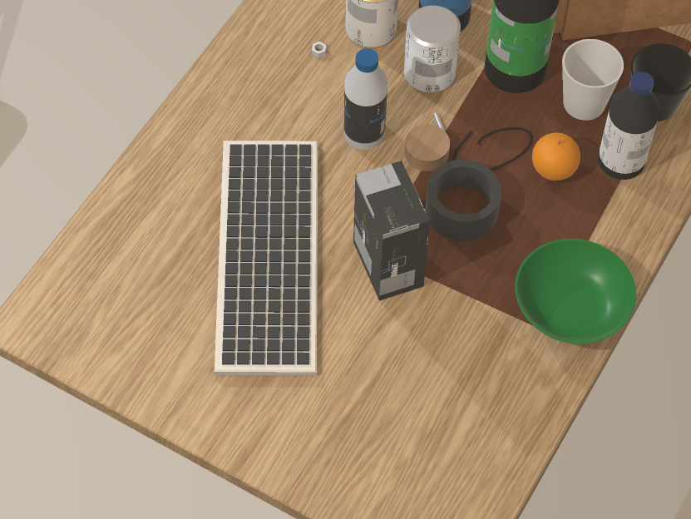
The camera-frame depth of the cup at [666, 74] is 2.44 m.
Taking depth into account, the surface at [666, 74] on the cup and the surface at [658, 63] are 0.02 m apart.
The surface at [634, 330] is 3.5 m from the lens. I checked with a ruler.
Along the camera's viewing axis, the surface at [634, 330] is 3.5 m out.
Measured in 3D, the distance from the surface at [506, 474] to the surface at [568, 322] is 0.24 m.
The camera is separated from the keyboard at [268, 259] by 2.42 m.
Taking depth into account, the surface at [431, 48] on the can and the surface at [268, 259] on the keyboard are 0.39 m apart.
